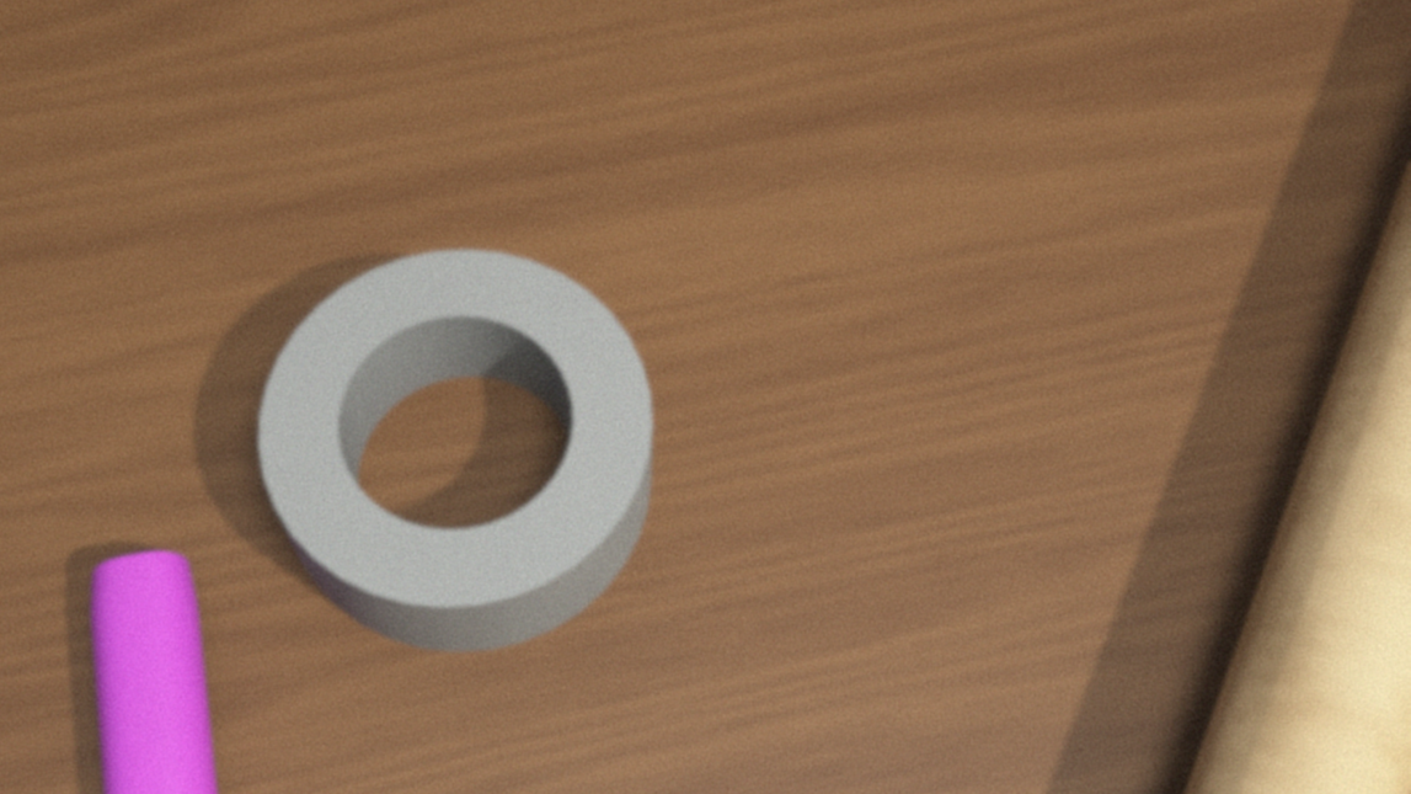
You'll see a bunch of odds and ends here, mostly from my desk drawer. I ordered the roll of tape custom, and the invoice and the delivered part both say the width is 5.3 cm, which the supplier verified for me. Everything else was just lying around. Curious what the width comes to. 5.3 cm
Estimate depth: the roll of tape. 25.5 cm
